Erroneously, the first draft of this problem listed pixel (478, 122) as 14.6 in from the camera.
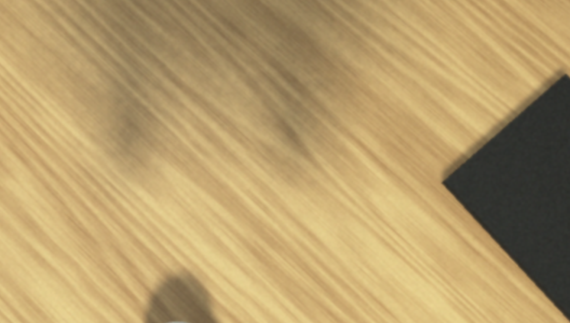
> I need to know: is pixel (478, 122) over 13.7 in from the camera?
no
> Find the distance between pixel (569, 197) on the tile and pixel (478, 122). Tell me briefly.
Approximately 1.6 in.
